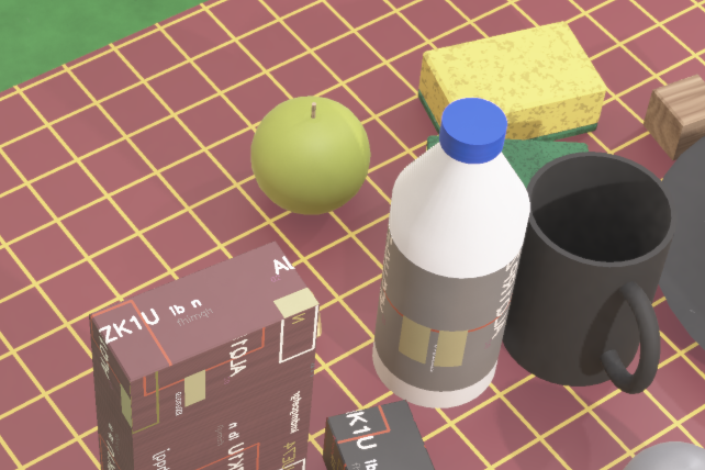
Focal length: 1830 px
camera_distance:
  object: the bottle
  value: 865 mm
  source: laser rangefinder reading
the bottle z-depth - 865 mm
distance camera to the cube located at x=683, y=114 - 1056 mm
